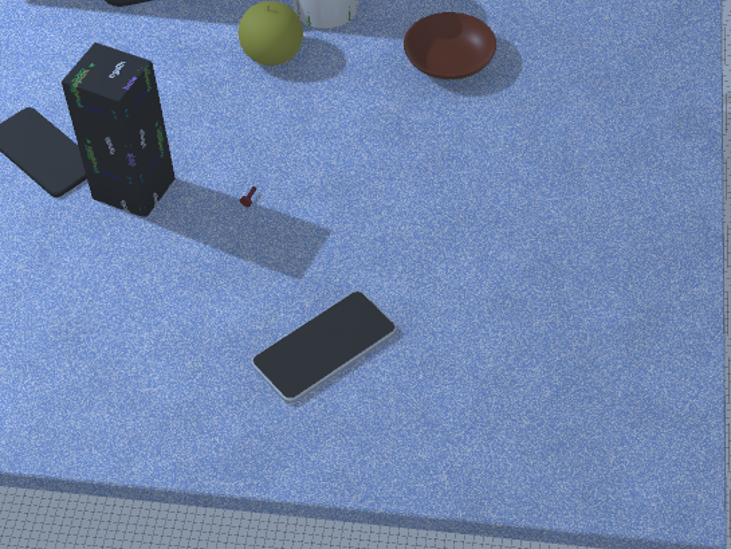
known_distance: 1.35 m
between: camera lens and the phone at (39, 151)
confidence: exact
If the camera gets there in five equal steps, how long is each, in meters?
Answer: 0.27 m.
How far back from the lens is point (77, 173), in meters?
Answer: Roughly 1.33 m.
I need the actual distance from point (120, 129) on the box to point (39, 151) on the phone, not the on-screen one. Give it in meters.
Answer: Roughly 0.16 m.
